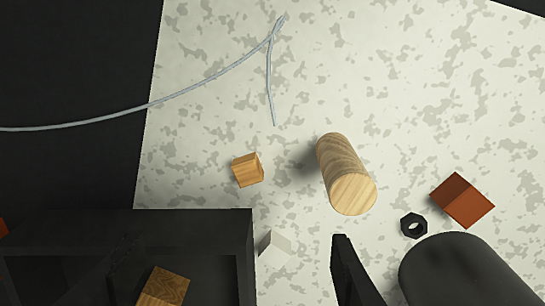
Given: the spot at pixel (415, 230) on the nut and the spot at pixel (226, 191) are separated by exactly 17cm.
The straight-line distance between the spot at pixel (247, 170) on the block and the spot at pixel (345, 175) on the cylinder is 9.2cm.
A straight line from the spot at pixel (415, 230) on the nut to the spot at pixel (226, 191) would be 17cm long.
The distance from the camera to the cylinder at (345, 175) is 18.9cm.
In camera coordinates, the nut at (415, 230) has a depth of 29.1cm.
